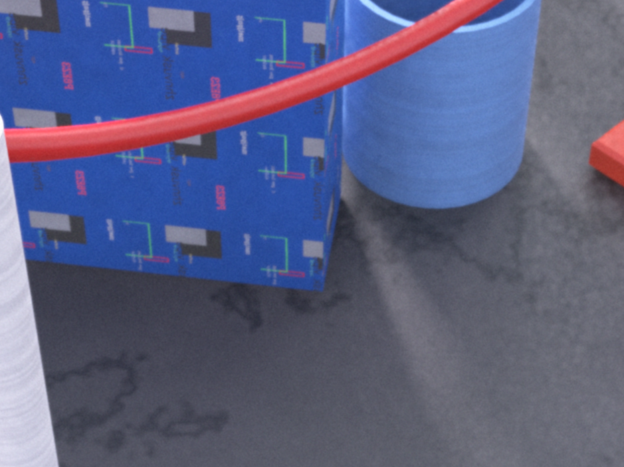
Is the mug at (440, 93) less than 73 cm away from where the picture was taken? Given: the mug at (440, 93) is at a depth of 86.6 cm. no
